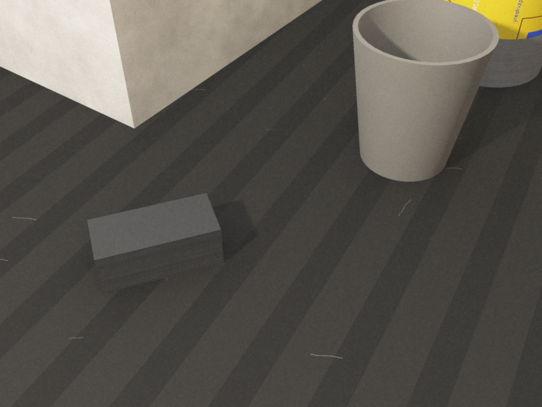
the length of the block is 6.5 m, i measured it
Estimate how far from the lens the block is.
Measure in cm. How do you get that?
6.5 m can't be right, so I'll go by the picture.
Physical size ≈ 6.5 cm
Opposite edges: (93, 257), (219, 225)
Apparent size = √((219 - 93)² + (257 - 225)²) = 130 px
Focal length ≈ 610 px
Depth = focal length · physical size / apparent size = 610 · 6.5 / 130 = 30.5 cm
